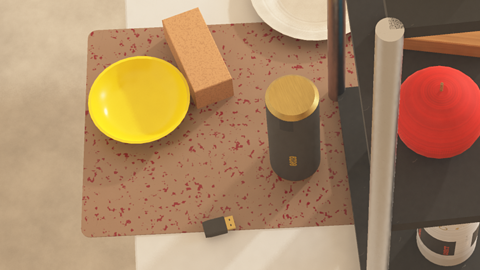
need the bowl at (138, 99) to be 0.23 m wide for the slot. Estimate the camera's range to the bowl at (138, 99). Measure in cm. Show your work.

Physical size ≈ 10.7 cm
Endpoints: (88, 99), (189, 99)
Size in pixels = 189 − 88 = 101 px
Focal length ≈ 1530 px
Distance from the camera = focal length × physical size / size in pixels = 1530 × 10.7 / 101 = 162.1 cm
